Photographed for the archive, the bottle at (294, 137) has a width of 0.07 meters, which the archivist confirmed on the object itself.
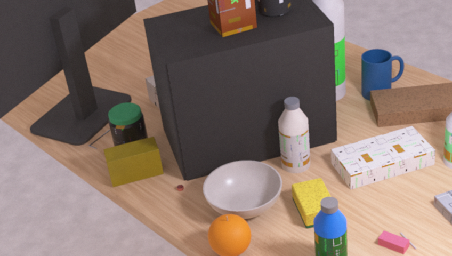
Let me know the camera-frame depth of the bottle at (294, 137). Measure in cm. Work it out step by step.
True span: about 7.0 cm (your figure)
Edges: (279, 136), (308, 133)
Span in the image = sqrt((308 - 279)^2 + (136 - 133)^2) = 29 px
Focal length: about 770 px
Depth = focal length * true span / span in the image = 770 * 7.0 / 29 = 185.9 cm
